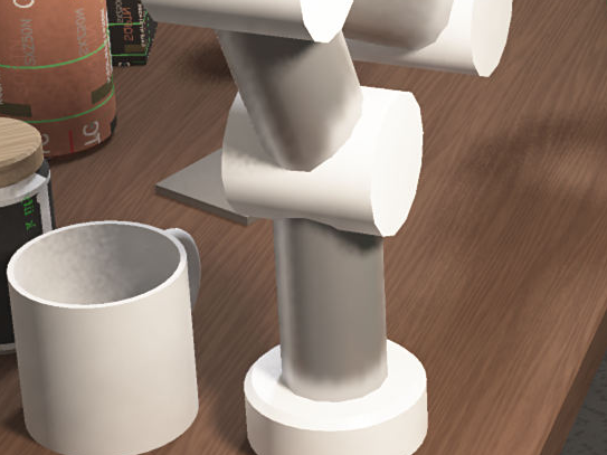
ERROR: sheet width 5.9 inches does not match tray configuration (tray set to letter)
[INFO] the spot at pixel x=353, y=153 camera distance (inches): 42.4
